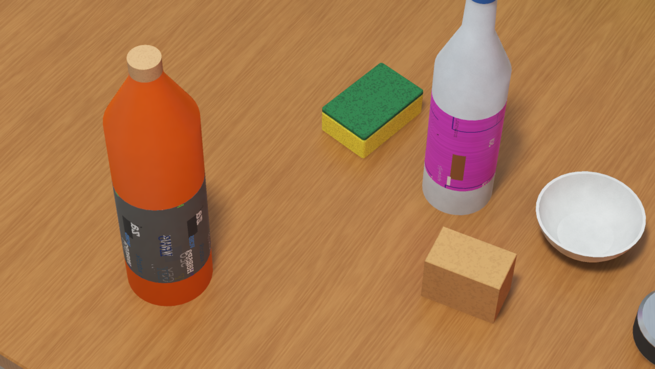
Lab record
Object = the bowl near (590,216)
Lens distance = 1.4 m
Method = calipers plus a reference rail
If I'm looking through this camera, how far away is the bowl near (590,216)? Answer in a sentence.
In camera coordinates, the bowl near (590,216) has a depth of 1.4 m.
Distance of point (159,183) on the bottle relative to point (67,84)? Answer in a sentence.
From point (159,183) on the bottle to point (67,84) it is 0.4 m.
